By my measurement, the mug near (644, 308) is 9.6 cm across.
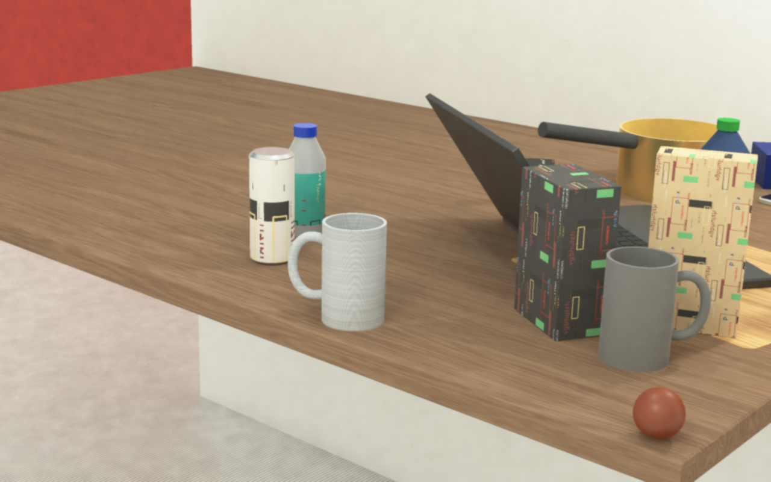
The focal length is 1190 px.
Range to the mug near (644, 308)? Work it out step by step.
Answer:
Real size: about 9.6 cm (as stated)
Edges: (602, 306), (708, 315)
Apparent size = sqrt((708 - 602)^2 + (315 - 306)^2) = 106 px
Distance from the camera = focal length * real size / apparent size = 1190 * 9.6 / 106 = 107.8 cm
